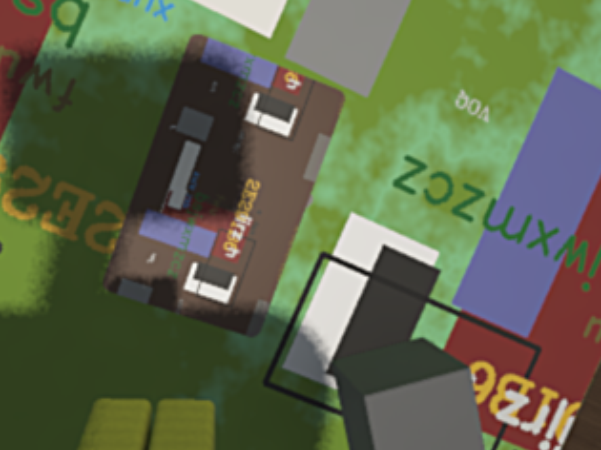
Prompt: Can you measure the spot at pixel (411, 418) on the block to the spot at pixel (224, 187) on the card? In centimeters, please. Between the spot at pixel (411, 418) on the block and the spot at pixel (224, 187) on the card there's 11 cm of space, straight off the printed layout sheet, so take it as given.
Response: 11 cm

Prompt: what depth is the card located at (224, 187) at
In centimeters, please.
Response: about 24.9 cm

